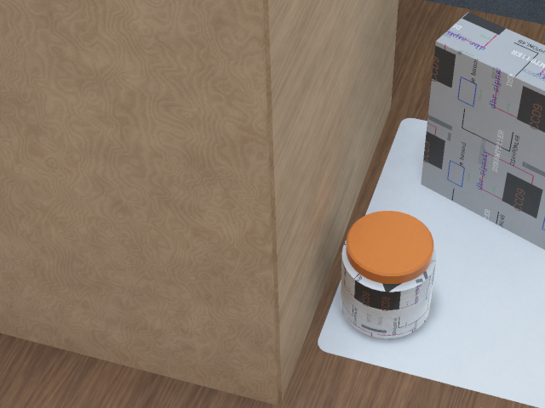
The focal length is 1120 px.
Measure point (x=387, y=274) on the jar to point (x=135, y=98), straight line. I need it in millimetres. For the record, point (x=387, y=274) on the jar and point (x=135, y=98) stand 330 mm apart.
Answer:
330 millimetres.
